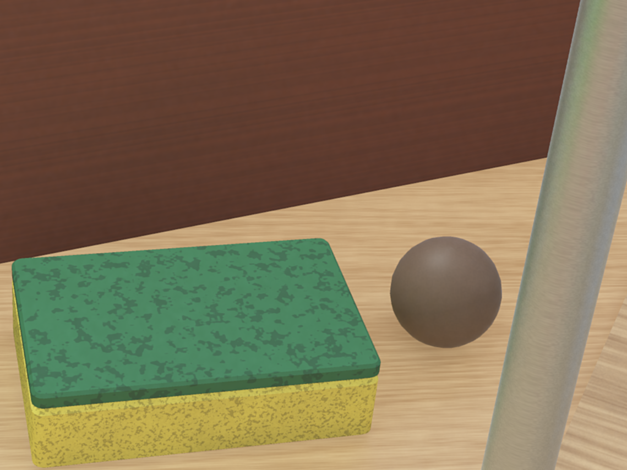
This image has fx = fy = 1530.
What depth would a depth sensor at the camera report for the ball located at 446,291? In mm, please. Approx. 524 millimetres.
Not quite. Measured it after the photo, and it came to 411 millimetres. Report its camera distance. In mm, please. 411 millimetres.
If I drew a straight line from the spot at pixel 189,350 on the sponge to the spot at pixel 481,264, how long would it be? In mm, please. Approx. 87 millimetres.
